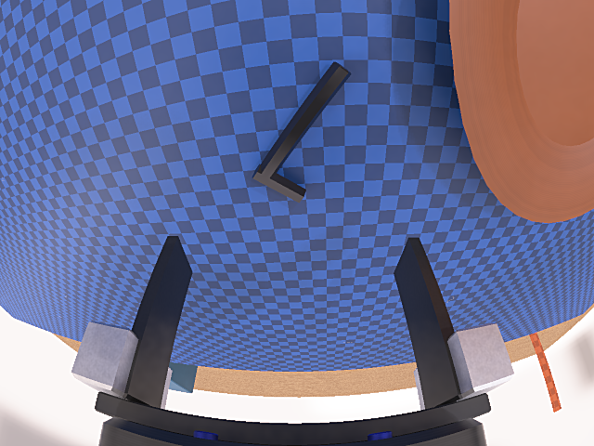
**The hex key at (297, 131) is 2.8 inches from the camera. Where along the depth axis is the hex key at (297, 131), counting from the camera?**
The depth is 2.8 inches.

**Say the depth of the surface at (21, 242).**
That's 4.6 inches.

